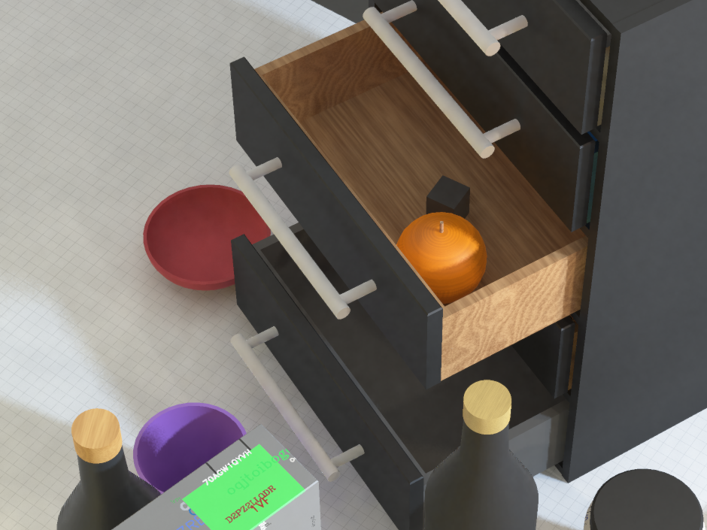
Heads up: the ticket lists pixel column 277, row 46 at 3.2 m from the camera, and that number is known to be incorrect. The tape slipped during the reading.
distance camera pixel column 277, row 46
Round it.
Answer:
2 m
